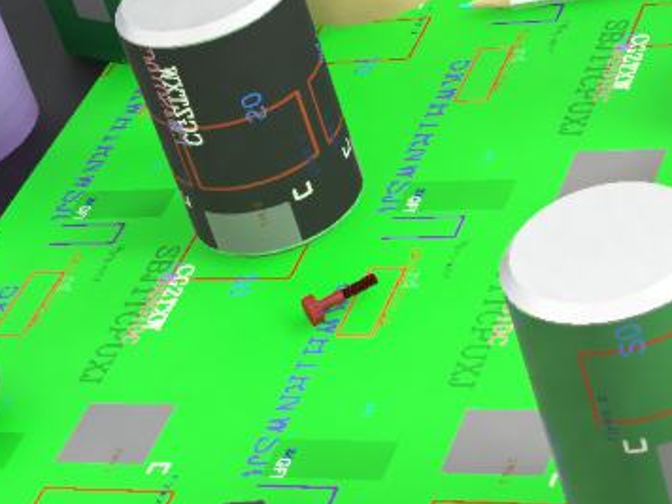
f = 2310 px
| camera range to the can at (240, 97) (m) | 0.893 |
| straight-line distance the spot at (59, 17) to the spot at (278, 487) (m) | 0.37 |
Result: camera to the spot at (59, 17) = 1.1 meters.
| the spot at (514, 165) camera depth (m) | 0.932 |
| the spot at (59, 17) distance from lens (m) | 1.1 |
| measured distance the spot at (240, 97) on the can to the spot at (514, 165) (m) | 0.122 |
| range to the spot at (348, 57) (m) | 1.038 |
